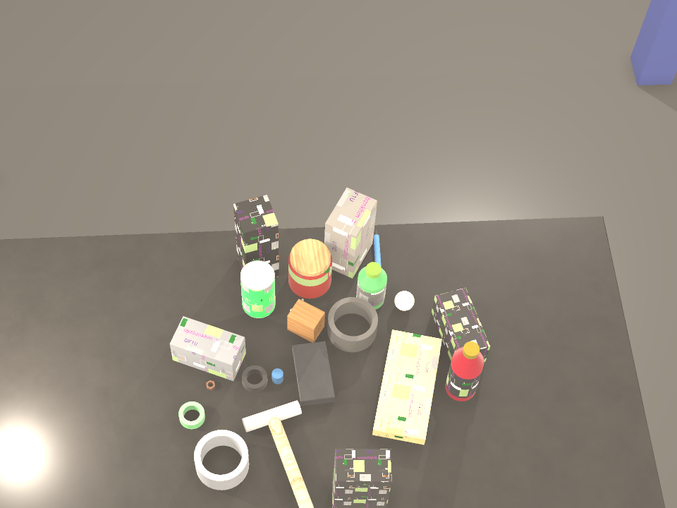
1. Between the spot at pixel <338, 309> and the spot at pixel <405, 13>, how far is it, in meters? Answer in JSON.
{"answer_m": 1.94}
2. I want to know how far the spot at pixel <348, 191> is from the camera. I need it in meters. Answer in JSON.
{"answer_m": 2.39}
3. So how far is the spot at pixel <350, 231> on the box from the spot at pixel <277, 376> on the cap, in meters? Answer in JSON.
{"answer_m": 0.31}
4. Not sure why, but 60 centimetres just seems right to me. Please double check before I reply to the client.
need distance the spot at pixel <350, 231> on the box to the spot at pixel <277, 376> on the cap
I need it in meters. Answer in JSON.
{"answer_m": 0.31}
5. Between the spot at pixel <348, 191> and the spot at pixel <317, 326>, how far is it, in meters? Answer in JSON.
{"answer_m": 0.27}
